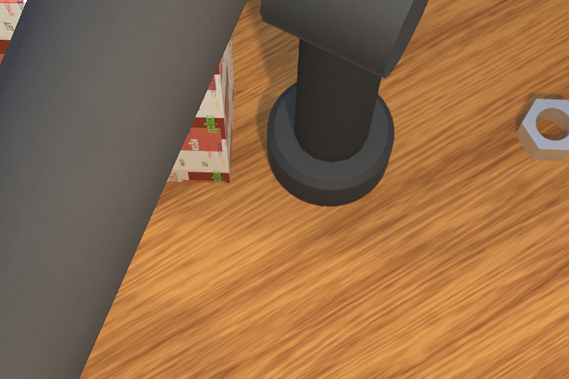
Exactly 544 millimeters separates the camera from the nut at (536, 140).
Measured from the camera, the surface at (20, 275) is 188 millimeters away.
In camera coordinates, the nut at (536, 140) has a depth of 544 millimeters.
